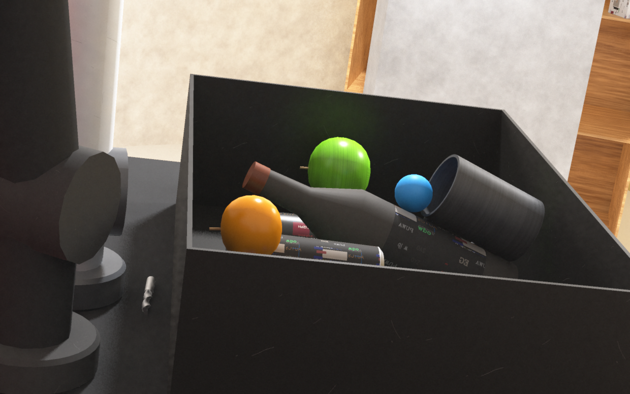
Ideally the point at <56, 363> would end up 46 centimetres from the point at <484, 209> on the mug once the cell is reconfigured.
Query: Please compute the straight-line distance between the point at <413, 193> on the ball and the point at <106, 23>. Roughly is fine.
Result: Approx. 36 centimetres.
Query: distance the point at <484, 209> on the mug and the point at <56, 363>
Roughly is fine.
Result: Approx. 47 centimetres.
